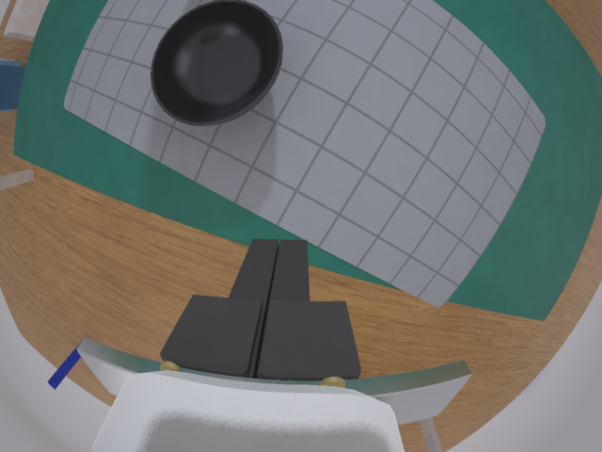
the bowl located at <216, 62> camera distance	8 in
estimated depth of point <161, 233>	49 in
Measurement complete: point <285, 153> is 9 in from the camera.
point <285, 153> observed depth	9 in
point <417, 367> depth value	61 in
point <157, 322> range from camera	57 in
